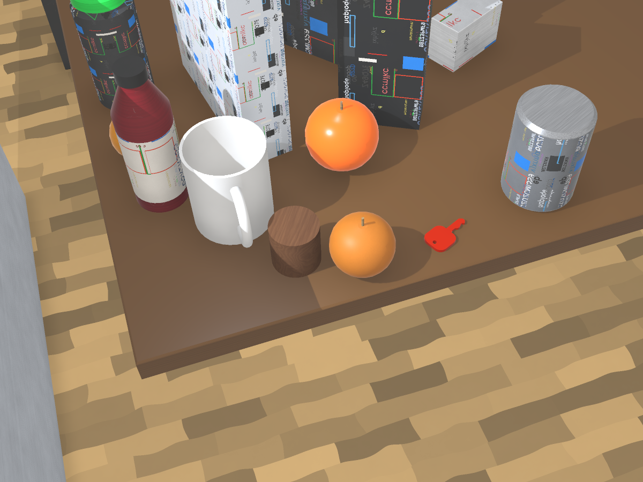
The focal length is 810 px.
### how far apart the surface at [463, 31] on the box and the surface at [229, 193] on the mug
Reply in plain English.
Roughly 0.357 m in a straight line.

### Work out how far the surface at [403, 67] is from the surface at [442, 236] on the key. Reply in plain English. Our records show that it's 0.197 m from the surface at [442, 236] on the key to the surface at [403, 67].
Based on your figure, 0.197 m.

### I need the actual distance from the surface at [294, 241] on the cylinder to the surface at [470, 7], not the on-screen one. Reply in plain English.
0.424 m

